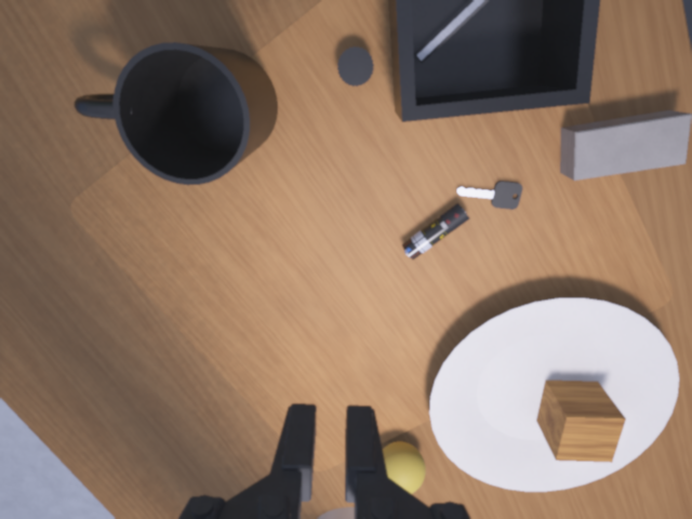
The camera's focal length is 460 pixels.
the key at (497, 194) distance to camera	31.9 centimetres
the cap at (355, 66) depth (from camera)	28.1 centimetres
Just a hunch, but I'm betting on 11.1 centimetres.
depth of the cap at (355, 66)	28.1 centimetres
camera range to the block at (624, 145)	28.4 centimetres
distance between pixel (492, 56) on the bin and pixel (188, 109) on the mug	19.9 centimetres
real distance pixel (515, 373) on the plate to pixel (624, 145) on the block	19.3 centimetres
